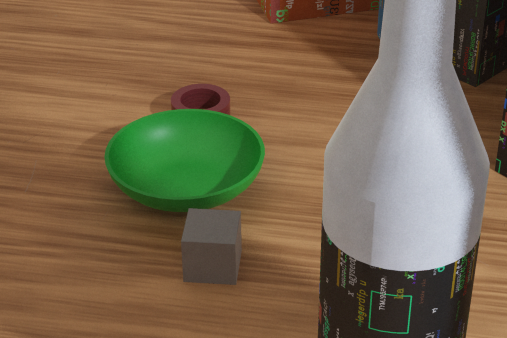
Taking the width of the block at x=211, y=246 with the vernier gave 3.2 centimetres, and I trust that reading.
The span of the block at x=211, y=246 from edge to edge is 3.2 centimetres.
